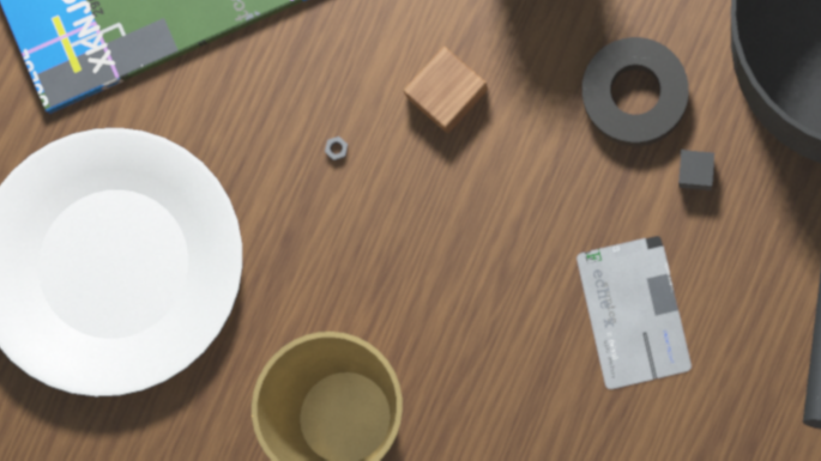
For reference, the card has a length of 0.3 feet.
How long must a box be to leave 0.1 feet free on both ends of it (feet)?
0.5 feet
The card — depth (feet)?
6 feet
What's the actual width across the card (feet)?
0.2 feet
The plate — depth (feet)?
6 feet
